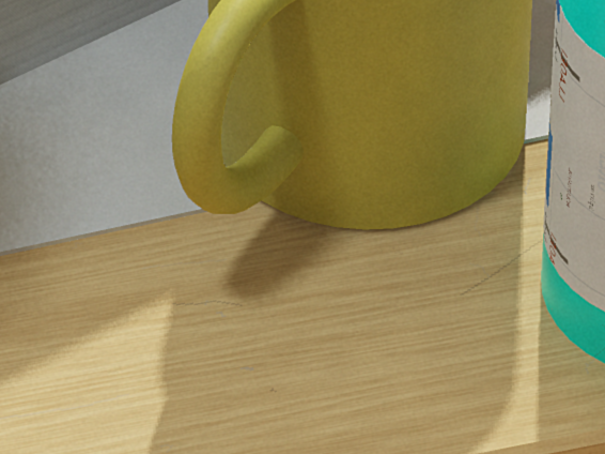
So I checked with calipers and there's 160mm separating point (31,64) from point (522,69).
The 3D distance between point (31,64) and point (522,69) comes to 160mm.
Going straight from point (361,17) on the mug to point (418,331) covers 95mm.
